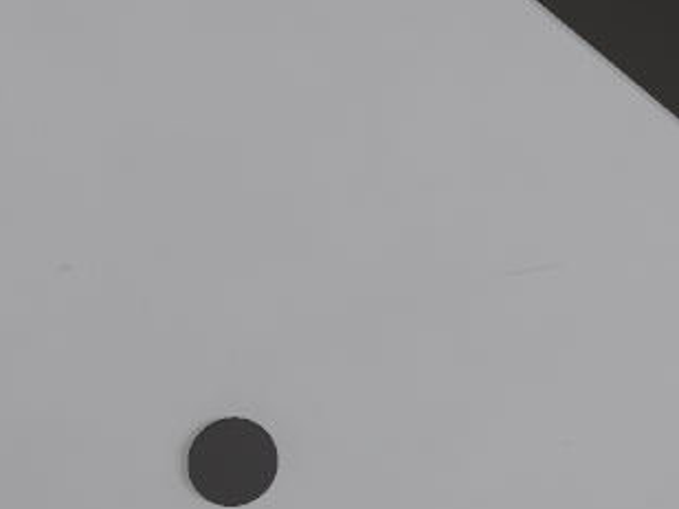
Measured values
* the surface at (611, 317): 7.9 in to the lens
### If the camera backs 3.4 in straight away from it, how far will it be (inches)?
11.3

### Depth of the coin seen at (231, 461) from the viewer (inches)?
7.4

